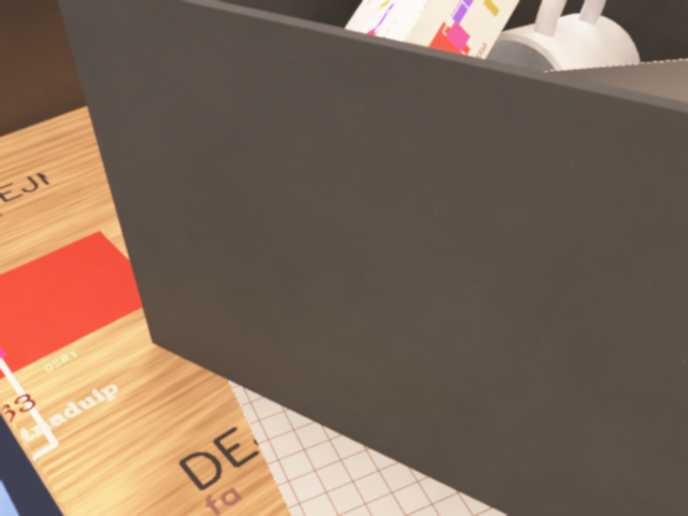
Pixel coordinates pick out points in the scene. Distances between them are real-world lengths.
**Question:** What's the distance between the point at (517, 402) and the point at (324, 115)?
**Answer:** 14 cm.

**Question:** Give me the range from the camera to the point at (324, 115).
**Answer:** 29.4 cm.

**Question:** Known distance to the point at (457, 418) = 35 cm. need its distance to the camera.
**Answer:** 35 cm.

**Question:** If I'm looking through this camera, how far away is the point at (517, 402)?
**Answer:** 32.2 cm.

